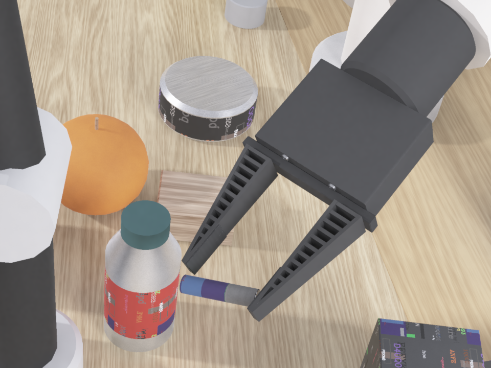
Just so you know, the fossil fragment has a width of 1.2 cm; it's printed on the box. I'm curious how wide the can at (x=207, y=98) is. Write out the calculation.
Distance from the camera ~ 75.9 cm
Opposite edges: (159, 95), (255, 102)
Size in the image = sqrt((255 - 159)**2 + (102 - 95)**2) = 96 px
Focal length ~ 890 px
Actual size = distance from the camera * size in the image / focal length = 75.9 * 96 / 890 = 8.2 cm
